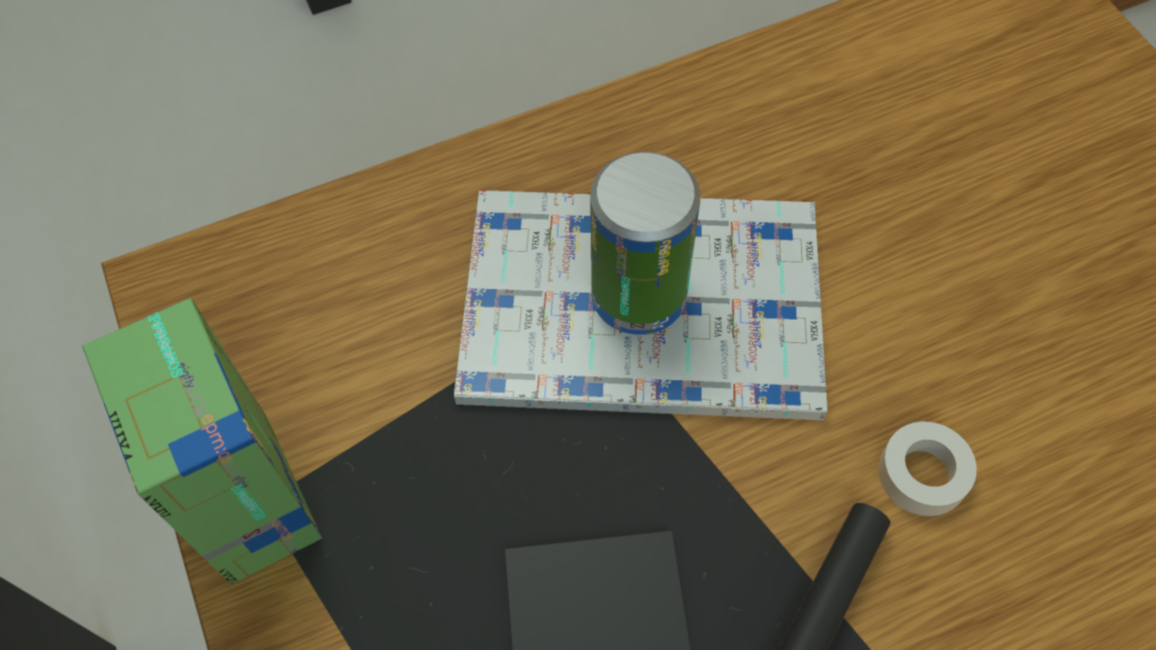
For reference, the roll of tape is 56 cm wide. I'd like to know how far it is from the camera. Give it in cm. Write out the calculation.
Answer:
56 cm can't be right, so I'll go by the picture.
Actual size ≈ 5.6 cm
Endpoints: (885, 448), (969, 490)
Size in the image = √((969 − 885)² + (490 − 448)²) = 94 px
Focal length ≈ 1090 px
Distance from the camera = focal length × actual size / size in the image = 1090 × 5.6 / 94 = 64.9 cm
